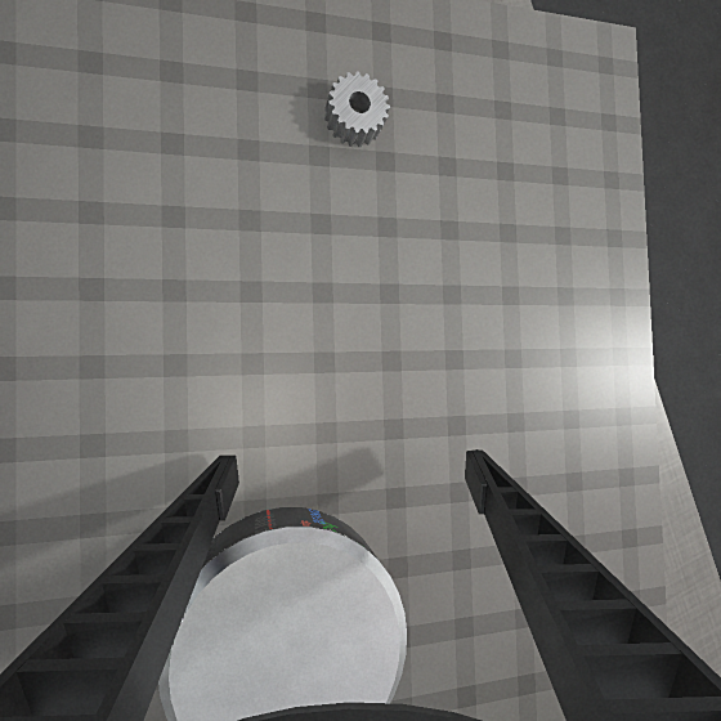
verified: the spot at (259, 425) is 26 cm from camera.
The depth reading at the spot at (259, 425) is 26 cm.
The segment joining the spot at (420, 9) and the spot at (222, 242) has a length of 19 cm.
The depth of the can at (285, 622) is 21 cm.
